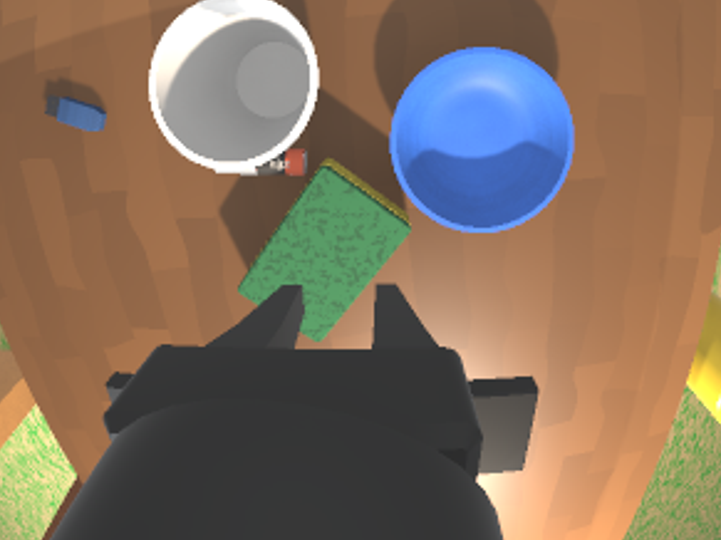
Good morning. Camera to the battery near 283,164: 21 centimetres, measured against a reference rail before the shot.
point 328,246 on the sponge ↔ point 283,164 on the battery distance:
4 centimetres
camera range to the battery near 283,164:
21 centimetres
